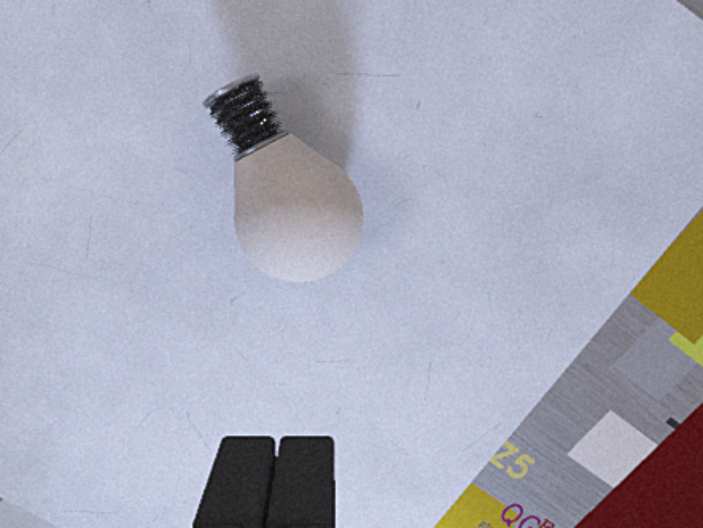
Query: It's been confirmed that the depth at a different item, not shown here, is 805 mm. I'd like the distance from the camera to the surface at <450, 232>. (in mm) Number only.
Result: 251
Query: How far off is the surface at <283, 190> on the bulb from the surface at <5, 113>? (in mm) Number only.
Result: 139
